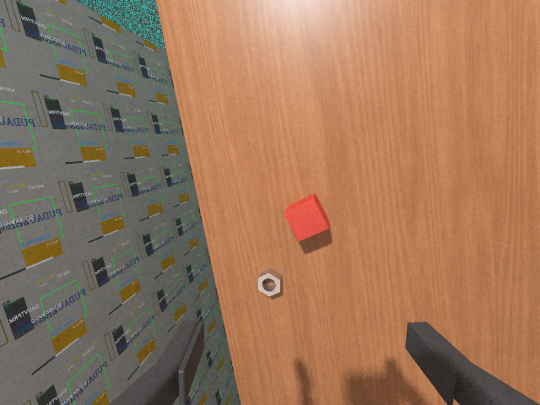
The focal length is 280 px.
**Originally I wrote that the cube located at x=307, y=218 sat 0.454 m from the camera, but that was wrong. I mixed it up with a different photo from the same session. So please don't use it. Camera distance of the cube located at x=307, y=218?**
0.344 m

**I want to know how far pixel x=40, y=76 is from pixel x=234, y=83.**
0.473 m

